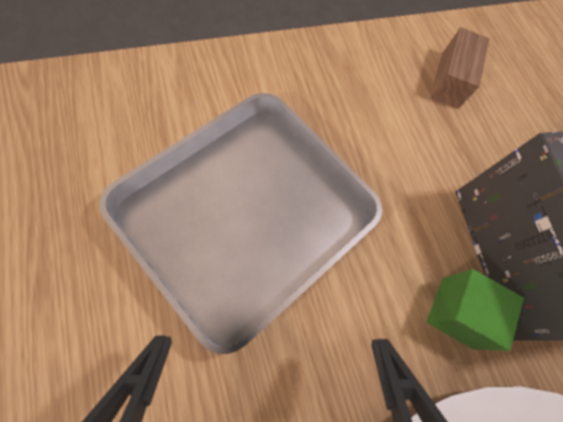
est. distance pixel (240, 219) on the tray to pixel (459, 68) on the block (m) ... 0.183
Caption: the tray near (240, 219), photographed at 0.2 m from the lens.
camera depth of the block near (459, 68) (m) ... 0.236
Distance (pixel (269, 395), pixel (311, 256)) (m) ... 0.077
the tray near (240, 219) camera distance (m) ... 0.2
